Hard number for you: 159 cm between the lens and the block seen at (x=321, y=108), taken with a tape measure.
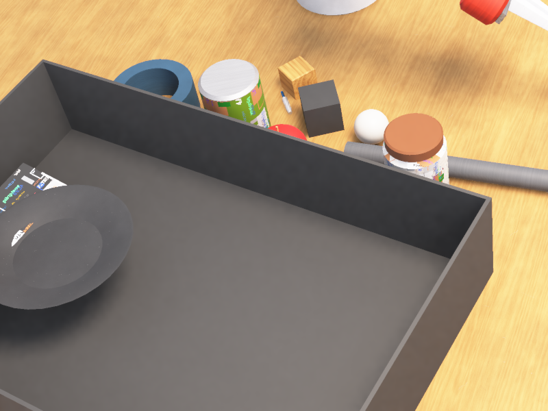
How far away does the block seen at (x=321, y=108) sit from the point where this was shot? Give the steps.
Distance from the camera ~ 159.0 cm (as stated)
So the depth is 159.0 cm.
